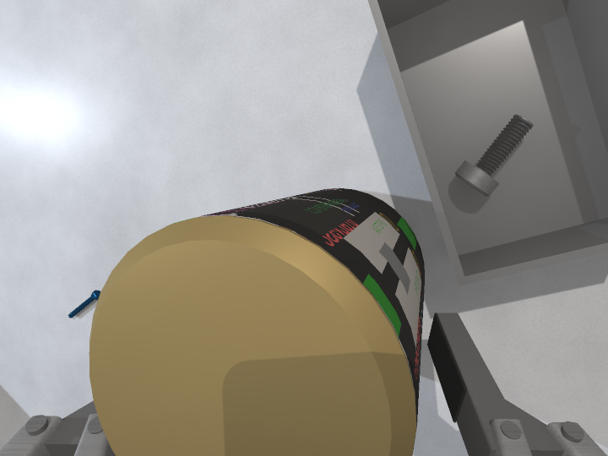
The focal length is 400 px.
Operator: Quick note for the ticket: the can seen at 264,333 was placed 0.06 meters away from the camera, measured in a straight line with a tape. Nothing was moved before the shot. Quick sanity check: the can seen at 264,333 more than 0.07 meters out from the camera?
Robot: No
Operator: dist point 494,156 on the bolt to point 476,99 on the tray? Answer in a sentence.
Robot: It comes to 0.02 meters.
